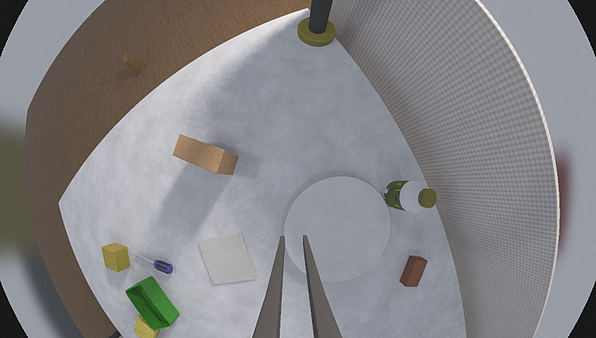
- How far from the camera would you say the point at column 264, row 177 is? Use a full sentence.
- The point at column 264, row 177 is at a depth of 37.2 cm.
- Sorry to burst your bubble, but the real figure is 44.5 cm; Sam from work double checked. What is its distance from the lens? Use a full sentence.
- The camera depth at the point at column 264, row 177 is 44.5 cm.
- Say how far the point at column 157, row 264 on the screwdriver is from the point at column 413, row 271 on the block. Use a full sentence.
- Measured point to point, the point at column 157, row 264 on the screwdriver and the point at column 413, row 271 on the block are 67.7 cm apart.
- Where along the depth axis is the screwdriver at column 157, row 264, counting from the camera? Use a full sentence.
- In camera coordinates, the screwdriver at column 157, row 264 has a depth of 39.6 cm.
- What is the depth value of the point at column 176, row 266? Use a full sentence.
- The range from the camera to the point at column 176, row 266 is 42.3 cm.
